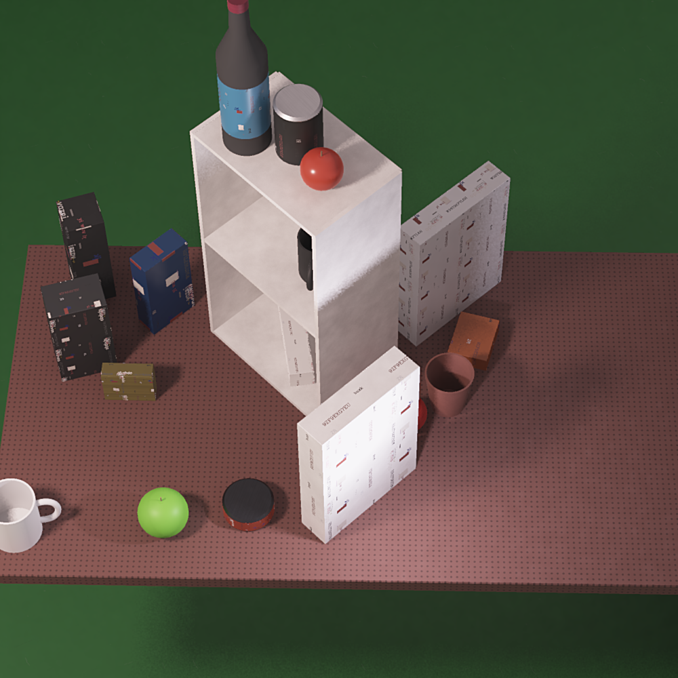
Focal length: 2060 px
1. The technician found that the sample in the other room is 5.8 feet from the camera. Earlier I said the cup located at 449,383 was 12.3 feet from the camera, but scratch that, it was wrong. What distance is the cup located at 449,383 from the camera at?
11.5 feet.
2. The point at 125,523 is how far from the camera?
11.1 feet.
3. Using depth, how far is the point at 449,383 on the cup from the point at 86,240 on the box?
2.2 feet.
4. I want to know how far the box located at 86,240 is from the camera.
11.4 feet.
